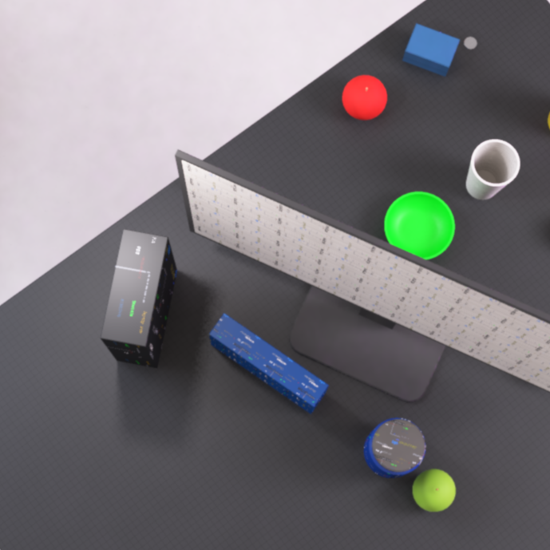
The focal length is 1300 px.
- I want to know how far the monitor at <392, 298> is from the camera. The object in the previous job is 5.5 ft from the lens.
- roughly 5.6 ft
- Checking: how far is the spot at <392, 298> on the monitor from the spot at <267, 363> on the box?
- roughly 0.8 ft
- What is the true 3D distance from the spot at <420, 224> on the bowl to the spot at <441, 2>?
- roughly 1.2 ft
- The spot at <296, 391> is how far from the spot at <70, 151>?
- roughly 3.9 ft
